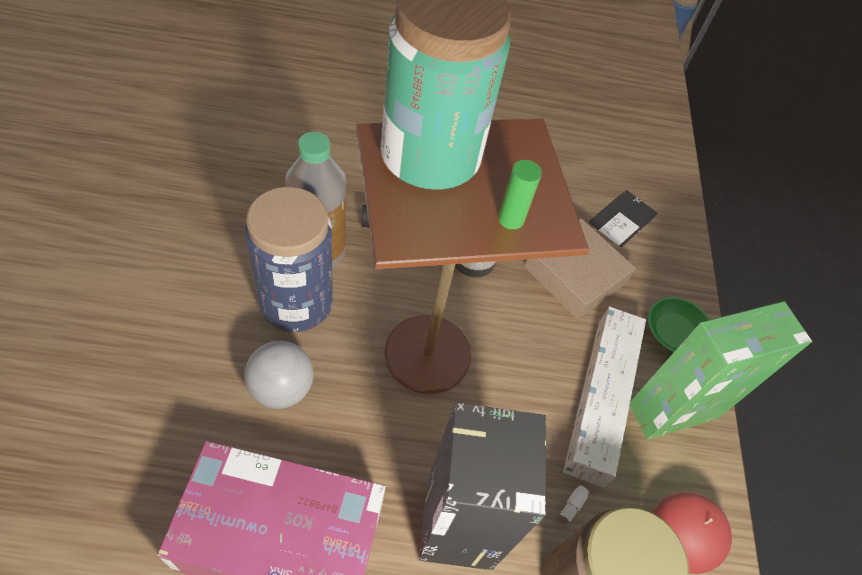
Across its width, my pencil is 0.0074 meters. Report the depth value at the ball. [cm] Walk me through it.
True span ≈ 6.4 cm
Edges: (244, 374), (312, 374)
Span in the image = 312 - 244 = 68 px
Focal length ≈ 670 px
Depth = focal length * true span / span in the image = 670 * 6.4 / 68 = 63.1 cm
